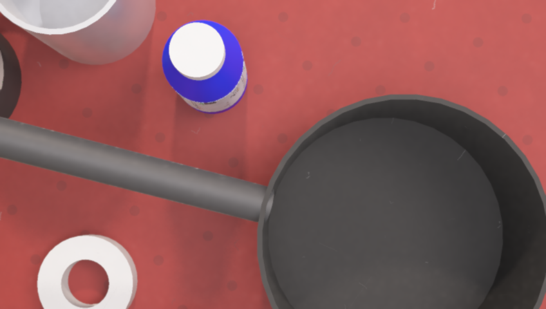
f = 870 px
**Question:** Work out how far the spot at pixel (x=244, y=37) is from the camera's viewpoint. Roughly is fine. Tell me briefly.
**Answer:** Estimated at 23 in.

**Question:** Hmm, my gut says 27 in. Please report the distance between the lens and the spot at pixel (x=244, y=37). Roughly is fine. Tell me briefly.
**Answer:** 23 in.

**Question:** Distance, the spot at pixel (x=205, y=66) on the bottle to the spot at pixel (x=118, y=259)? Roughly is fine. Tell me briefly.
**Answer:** approx 6 in

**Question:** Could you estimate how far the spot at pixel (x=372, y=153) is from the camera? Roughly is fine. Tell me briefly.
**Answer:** It's 23 in away.

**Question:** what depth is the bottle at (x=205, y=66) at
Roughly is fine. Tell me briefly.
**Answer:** Maybe 19 in.

